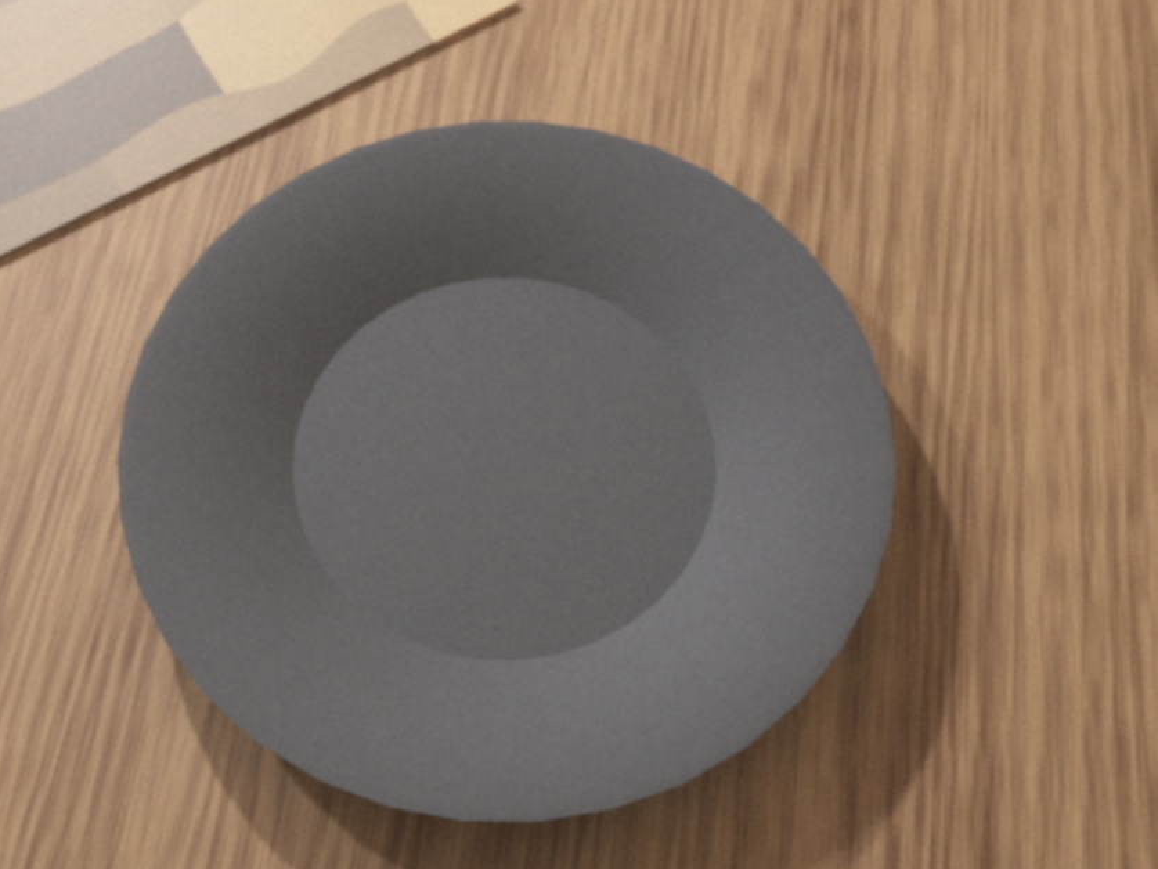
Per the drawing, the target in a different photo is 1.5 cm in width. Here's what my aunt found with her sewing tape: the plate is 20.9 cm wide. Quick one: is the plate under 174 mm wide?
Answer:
No.
